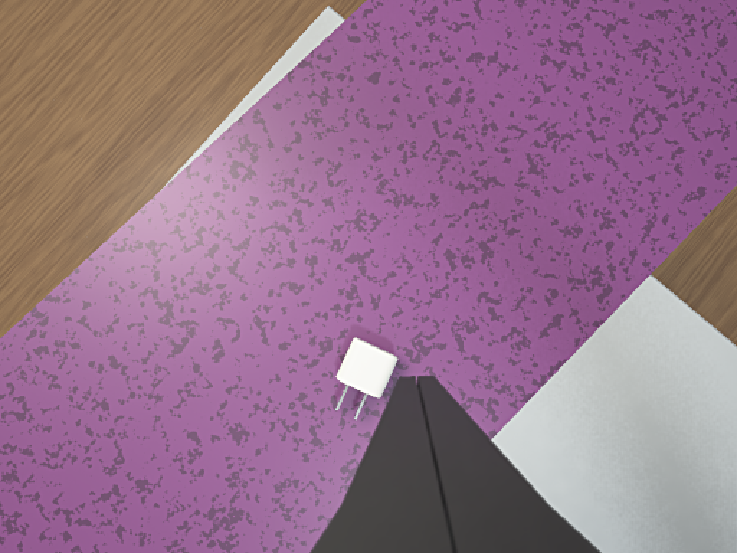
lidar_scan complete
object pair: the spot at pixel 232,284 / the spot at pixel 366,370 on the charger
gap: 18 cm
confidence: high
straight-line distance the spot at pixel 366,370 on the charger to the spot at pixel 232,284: 18 cm.
